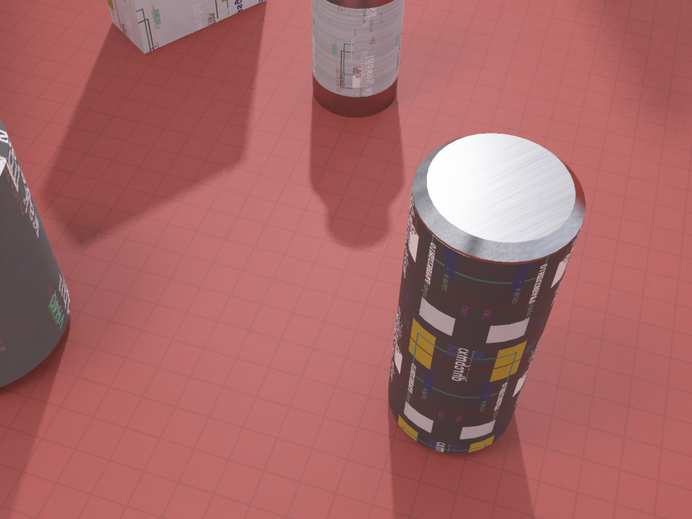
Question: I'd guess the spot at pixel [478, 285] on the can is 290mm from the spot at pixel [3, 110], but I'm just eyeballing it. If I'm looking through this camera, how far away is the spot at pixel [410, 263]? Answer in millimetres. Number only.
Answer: 282

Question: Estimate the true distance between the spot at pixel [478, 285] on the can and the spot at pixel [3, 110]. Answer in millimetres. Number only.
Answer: 323

